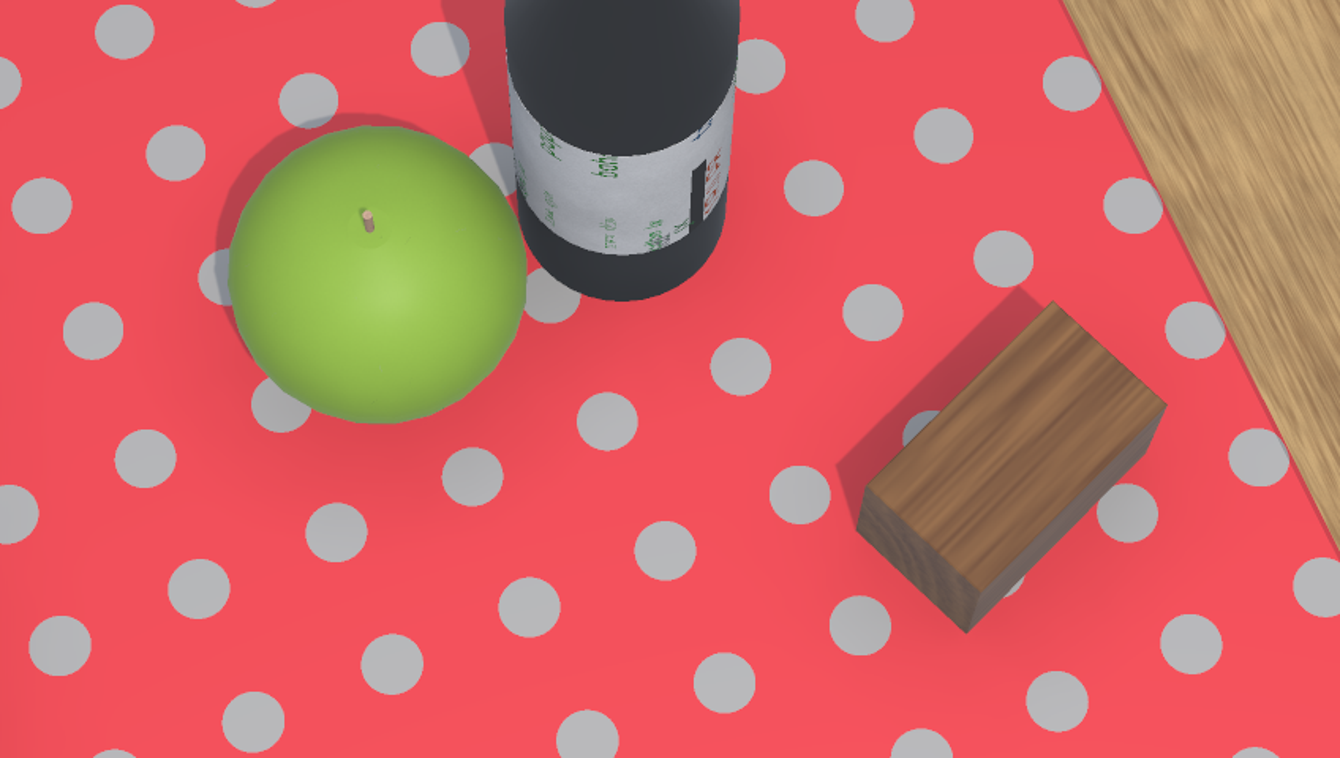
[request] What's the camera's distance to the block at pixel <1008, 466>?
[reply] 1041 mm
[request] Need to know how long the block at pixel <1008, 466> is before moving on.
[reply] 84 mm
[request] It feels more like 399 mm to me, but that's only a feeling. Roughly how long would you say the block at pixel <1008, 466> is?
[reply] 84 mm
